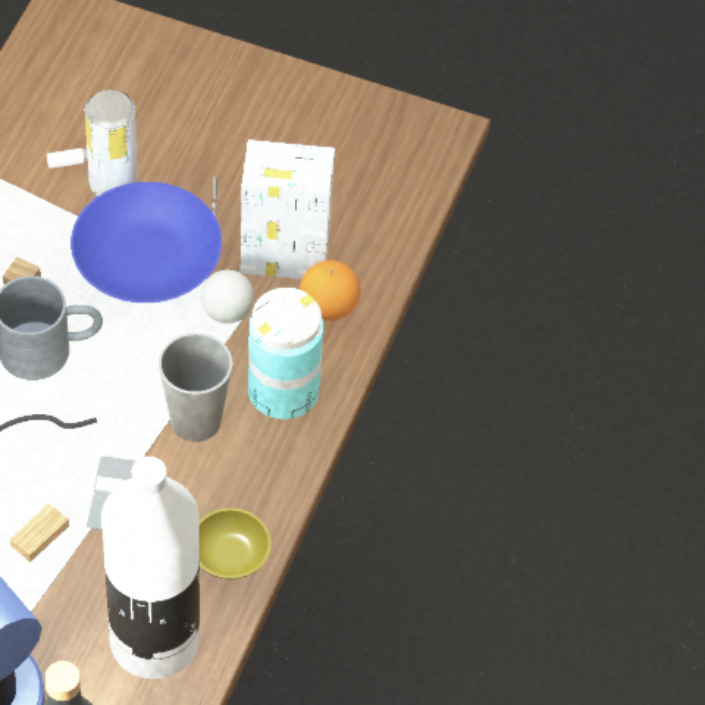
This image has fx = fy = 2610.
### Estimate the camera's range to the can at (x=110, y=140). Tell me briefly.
About 276 cm.

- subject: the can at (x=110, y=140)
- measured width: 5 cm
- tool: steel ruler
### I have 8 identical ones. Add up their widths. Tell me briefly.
Going by the figure you gave, it's 40 cm.

